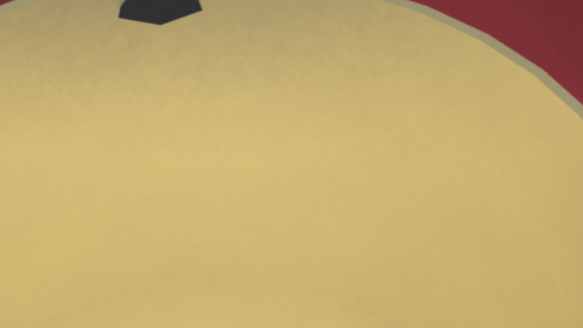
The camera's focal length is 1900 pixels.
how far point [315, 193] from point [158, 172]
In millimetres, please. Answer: Estimated: 43mm.
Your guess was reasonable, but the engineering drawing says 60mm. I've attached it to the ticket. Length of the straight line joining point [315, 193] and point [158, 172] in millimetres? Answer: 60mm, going by the figure you gave.
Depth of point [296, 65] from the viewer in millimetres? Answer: 683mm.
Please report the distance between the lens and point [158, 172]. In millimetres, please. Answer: The depth is 721mm.
